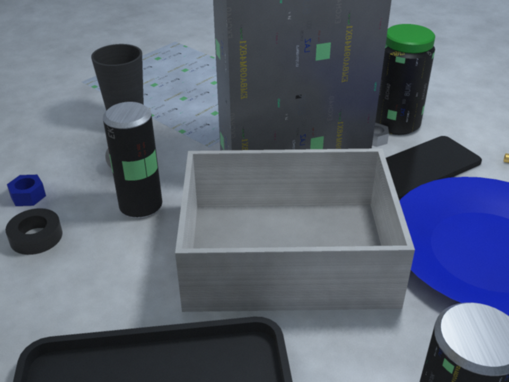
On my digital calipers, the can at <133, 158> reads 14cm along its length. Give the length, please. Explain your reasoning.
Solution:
True size = 14.0 cm, as given
There's nothing to calculate: the length is 14.0 cm.
